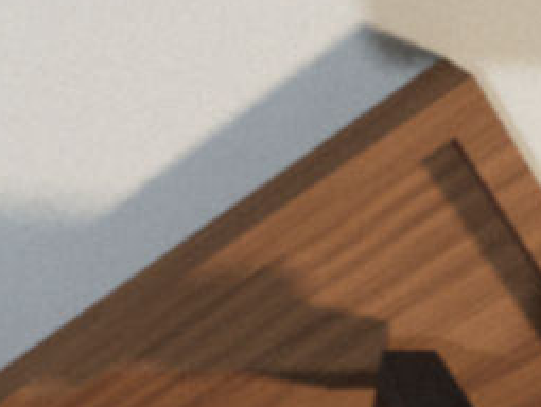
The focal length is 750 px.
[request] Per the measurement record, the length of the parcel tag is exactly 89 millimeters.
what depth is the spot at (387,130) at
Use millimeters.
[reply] 122 millimeters.
